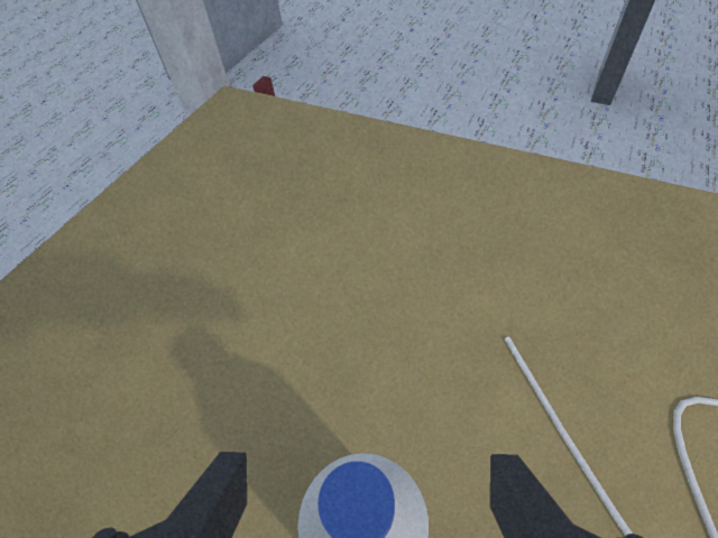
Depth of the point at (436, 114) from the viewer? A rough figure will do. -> Its depth is about 77 inches.
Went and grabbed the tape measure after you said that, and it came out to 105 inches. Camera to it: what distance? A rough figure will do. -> 105 inches from the camera.
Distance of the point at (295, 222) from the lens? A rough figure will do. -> The camera is 26 inches from the point at (295, 222).
